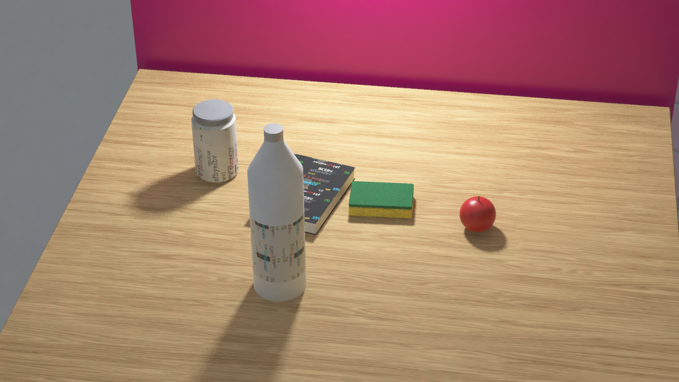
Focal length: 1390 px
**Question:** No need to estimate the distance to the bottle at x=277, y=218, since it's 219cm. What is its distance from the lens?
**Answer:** 219cm

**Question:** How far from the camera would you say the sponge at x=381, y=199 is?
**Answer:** 247cm

